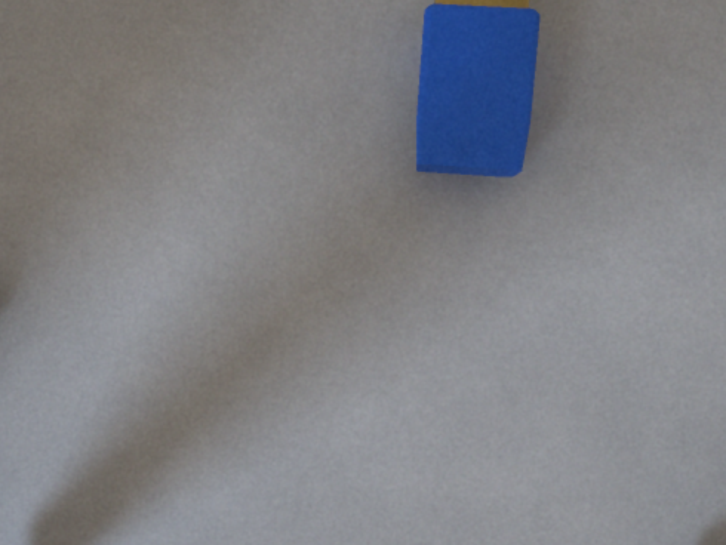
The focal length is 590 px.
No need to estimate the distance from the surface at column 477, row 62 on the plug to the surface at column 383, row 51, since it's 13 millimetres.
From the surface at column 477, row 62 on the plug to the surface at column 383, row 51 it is 13 millimetres.
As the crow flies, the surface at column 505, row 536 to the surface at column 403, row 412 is 20 millimetres.
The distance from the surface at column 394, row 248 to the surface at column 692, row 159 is 35 millimetres.
